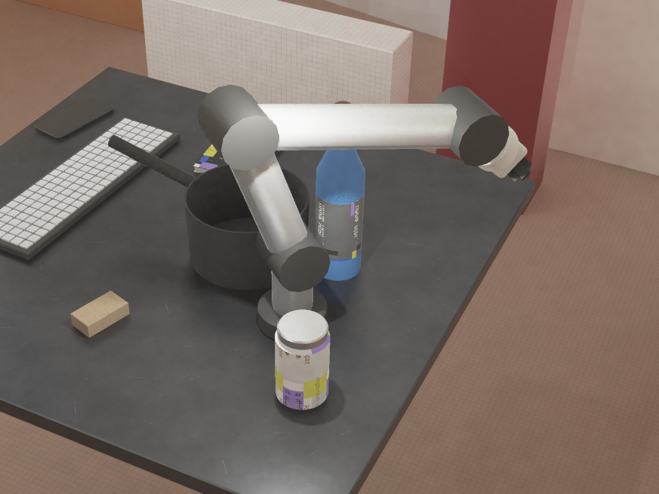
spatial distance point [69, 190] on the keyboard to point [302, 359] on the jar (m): 0.67
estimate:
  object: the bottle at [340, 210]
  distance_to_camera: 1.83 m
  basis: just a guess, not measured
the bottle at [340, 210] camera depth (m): 1.69
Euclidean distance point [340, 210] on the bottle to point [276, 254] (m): 0.16
